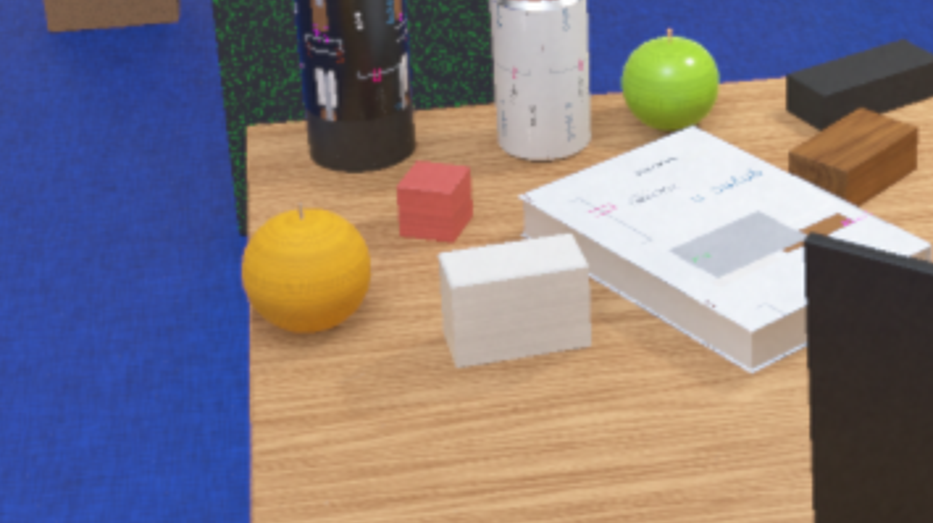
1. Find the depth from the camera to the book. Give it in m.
1.33 meters
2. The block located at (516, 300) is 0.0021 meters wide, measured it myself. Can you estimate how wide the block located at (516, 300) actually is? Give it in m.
That 0.0021 meters doesn't fit this picture. I'd estimate 0.09 meters.
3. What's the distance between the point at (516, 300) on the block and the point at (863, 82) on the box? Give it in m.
0.39 meters
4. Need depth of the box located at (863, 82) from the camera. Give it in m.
1.53 meters
